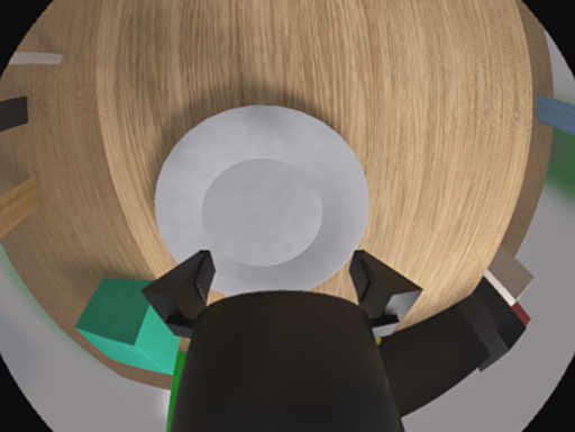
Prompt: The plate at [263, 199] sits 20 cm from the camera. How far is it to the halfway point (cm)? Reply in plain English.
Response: That comes to 10 cm.

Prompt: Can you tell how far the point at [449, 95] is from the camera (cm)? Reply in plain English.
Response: Seen from the camera, the point at [449, 95] lies at a depth of 16.1 cm.

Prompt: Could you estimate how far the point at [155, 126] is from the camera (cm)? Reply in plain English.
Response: The range from the camera to the point at [155, 126] is 15.2 cm.

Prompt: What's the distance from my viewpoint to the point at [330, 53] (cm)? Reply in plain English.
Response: The depth at the point at [330, 53] is 14 cm.

